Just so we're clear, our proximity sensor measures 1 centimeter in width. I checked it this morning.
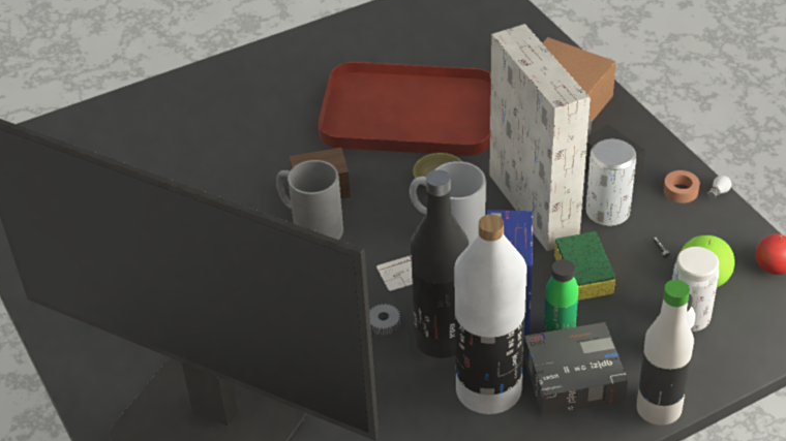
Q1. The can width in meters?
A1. 0.06

